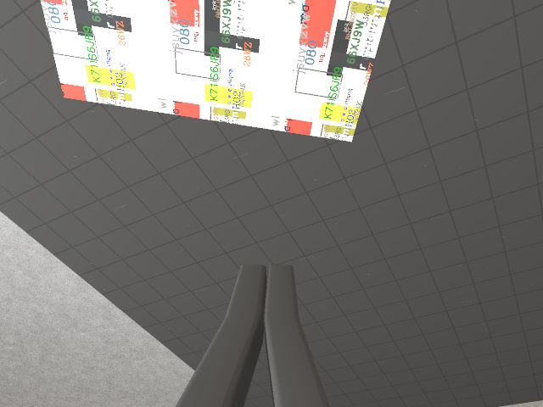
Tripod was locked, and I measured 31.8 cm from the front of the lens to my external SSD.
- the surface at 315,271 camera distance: 53.3 cm
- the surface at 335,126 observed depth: 39.3 cm
